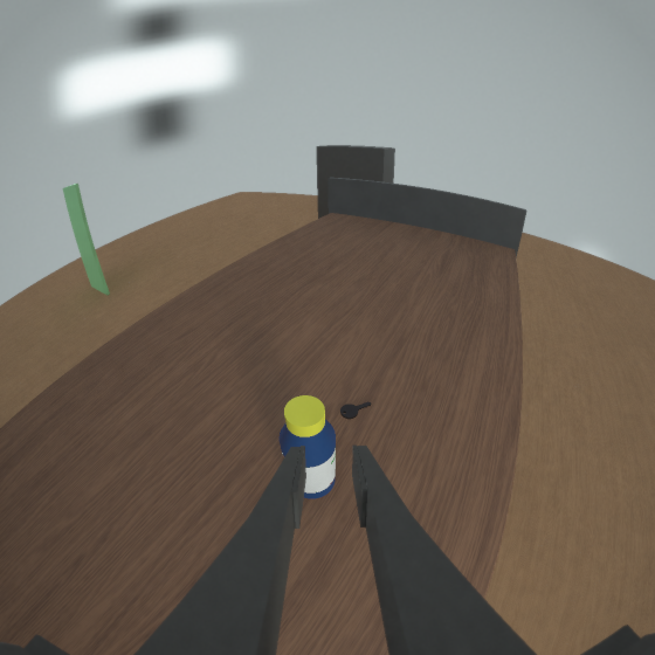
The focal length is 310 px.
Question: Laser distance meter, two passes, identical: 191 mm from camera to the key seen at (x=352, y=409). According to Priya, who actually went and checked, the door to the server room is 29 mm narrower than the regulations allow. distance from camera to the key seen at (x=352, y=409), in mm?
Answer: 191 mm

